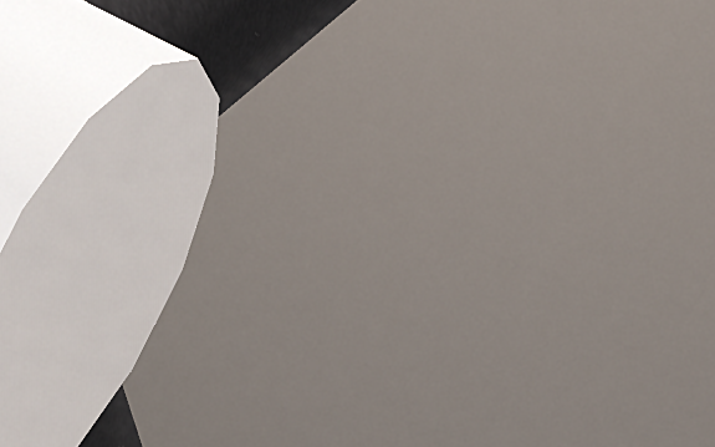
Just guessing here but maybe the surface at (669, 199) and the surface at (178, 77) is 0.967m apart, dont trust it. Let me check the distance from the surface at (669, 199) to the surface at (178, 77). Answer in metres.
Around 0.667m, point to point.
